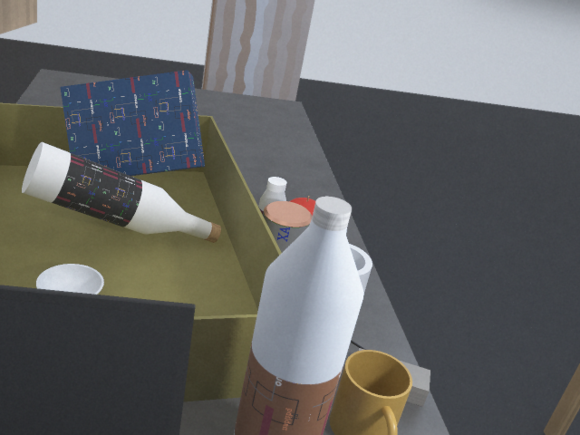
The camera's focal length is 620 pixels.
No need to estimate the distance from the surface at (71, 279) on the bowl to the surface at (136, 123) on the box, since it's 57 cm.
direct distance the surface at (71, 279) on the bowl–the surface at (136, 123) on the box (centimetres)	57
